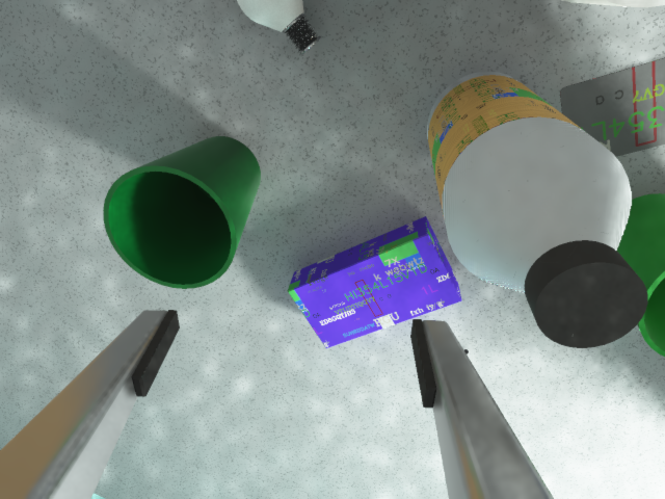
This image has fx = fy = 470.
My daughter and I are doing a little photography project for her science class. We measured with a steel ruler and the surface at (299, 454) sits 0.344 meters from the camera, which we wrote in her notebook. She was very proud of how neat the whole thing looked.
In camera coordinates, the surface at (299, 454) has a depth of 0.344 meters.
